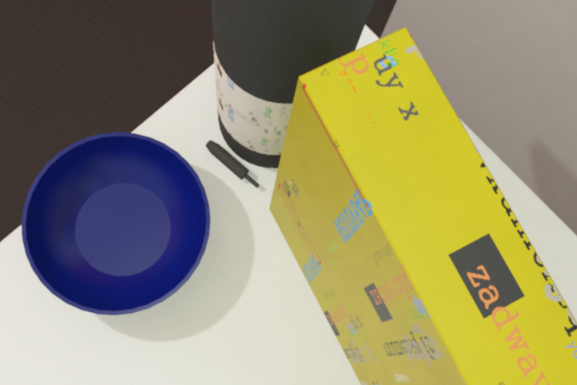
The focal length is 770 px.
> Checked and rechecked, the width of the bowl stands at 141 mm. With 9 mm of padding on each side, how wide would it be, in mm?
159 mm.
